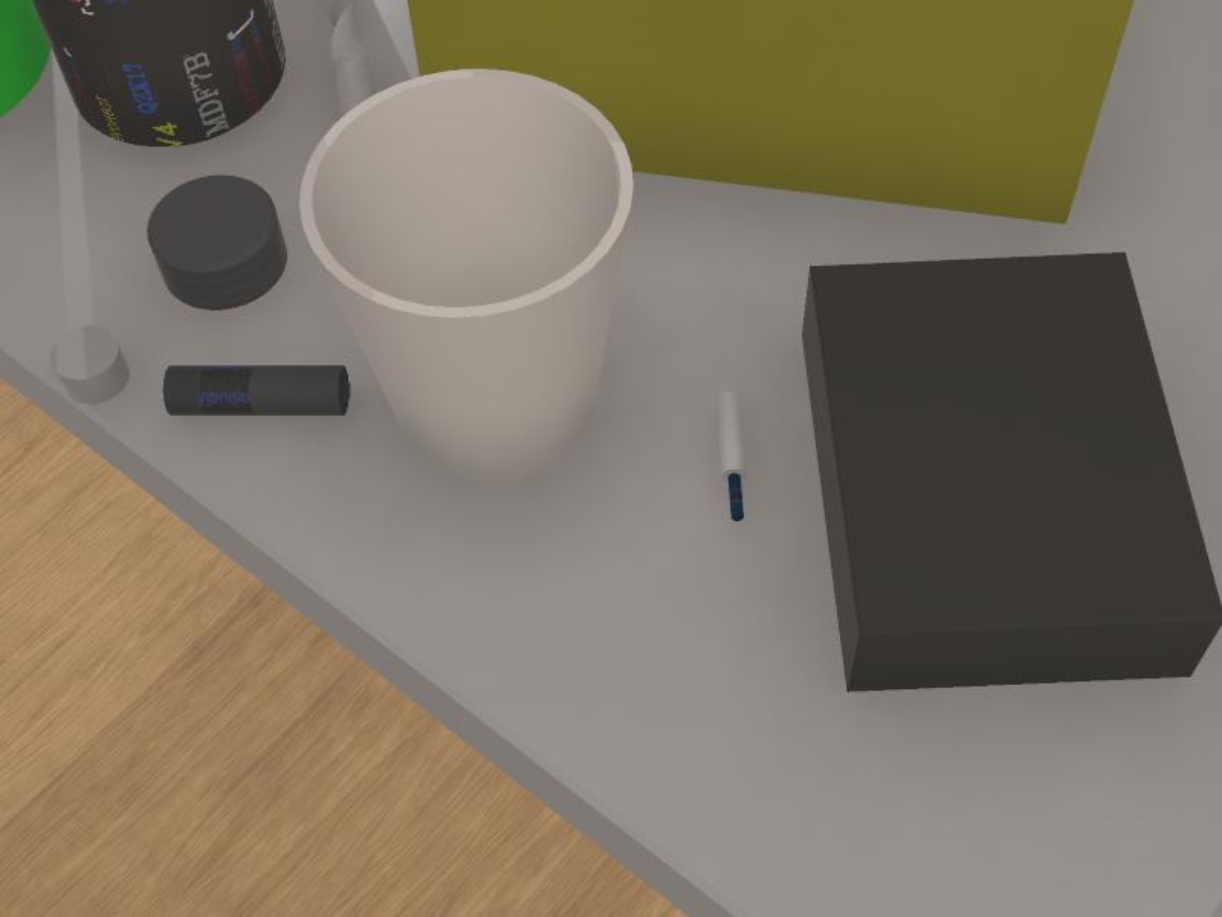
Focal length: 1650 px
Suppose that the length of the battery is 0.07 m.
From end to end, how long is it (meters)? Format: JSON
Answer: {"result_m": 0.07}
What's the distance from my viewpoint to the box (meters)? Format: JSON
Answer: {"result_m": 0.564}
